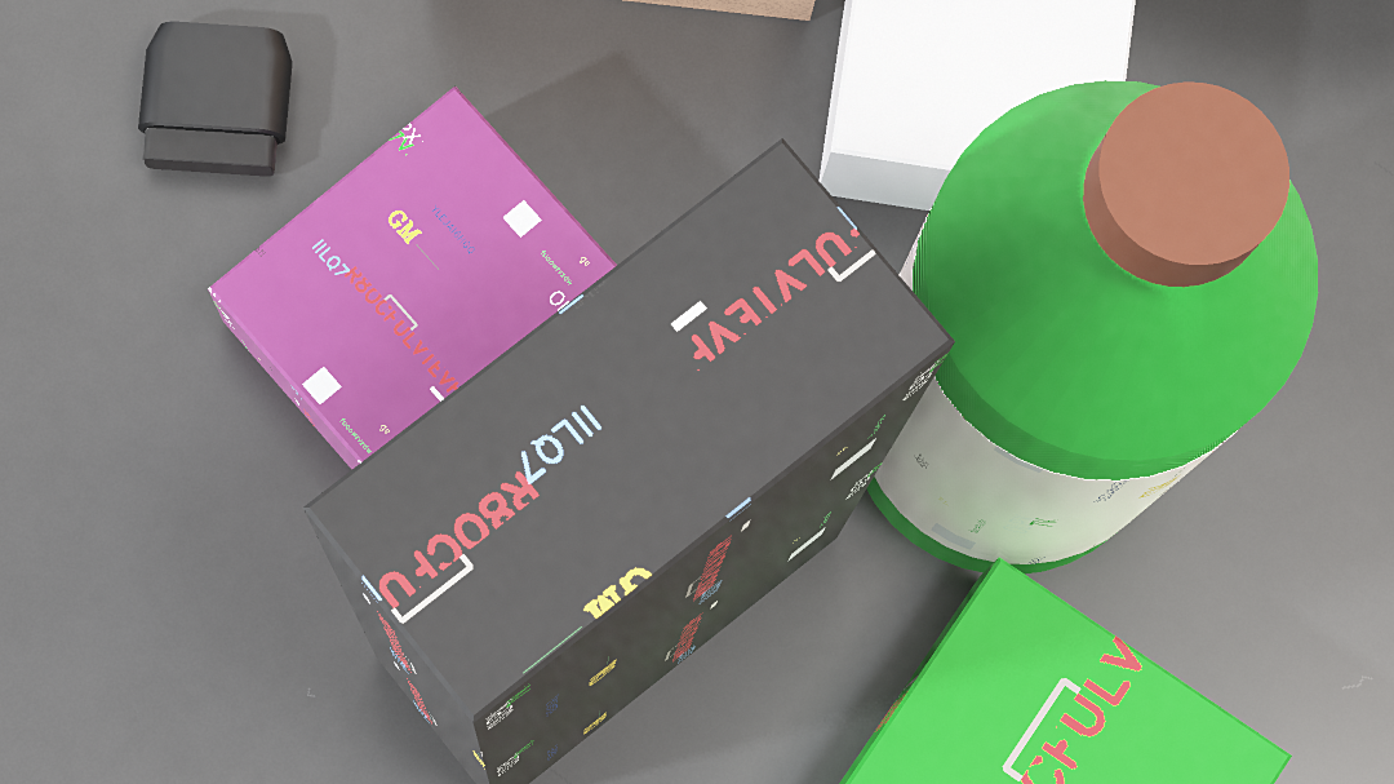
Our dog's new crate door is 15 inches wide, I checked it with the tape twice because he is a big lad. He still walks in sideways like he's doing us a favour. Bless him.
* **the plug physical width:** 1.3 inches
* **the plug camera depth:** 23.6 inches
